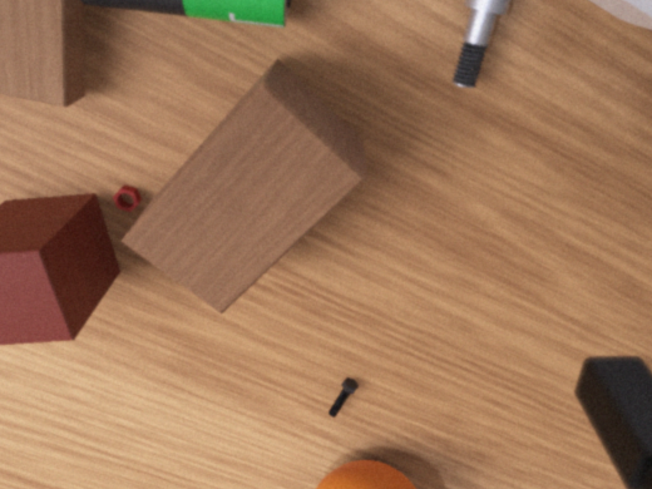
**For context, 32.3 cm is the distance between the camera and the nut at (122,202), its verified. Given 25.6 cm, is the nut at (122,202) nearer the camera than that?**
nope

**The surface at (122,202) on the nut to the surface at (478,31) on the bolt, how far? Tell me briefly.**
21.4 cm

